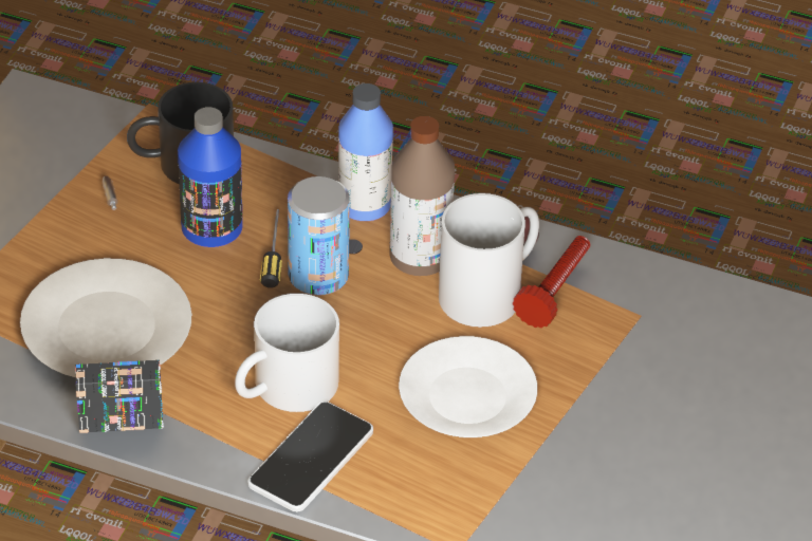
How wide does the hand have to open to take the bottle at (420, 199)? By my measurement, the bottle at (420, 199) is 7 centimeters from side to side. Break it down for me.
True size = 7.0 cm (from the question)
So the width is 7.0 cm.
